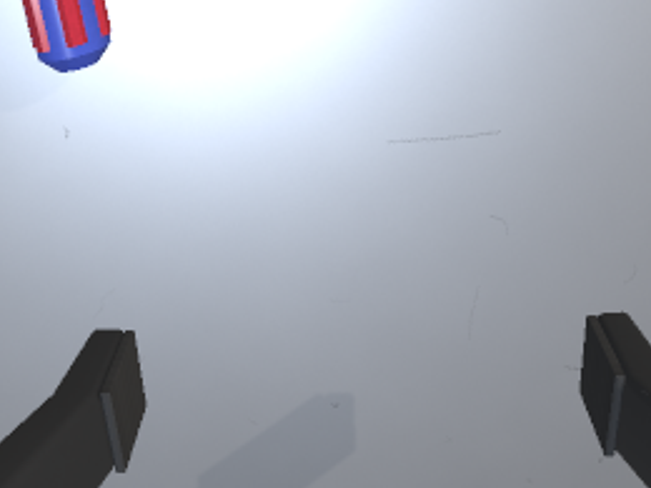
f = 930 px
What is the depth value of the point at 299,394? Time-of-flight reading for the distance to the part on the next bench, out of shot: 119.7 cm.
20.8 cm.

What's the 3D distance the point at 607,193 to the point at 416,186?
4.1 cm.

